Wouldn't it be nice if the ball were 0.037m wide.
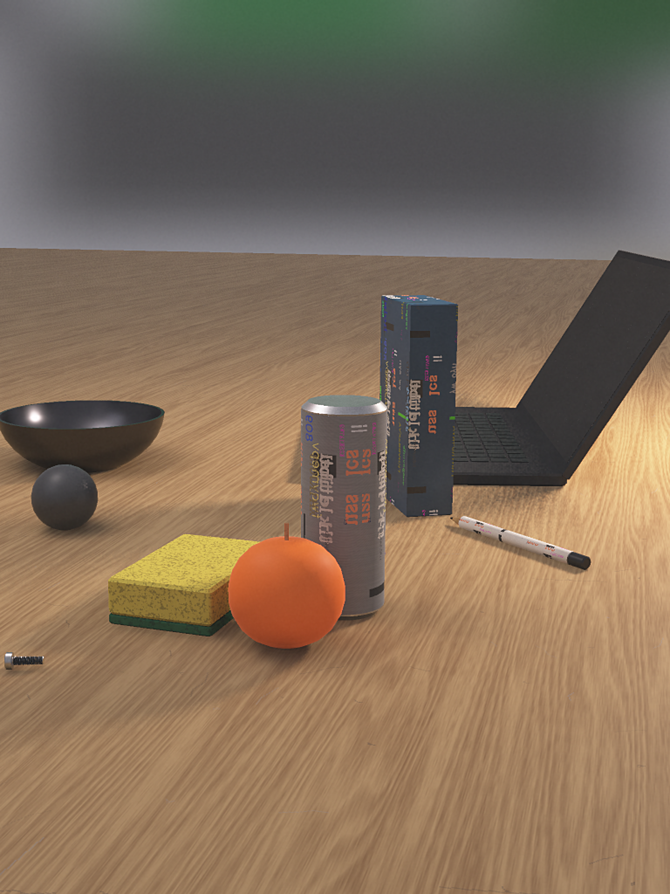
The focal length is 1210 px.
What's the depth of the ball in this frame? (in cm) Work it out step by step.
Physical span ≈ 4.9 cm
Edge pixels: (31, 497), (97, 497)
Span in the image = 97 - 31 = 66 px
Depth = focal length · physical span / span in the image = 1210 · 4.9 / 66 = 89.8 cm
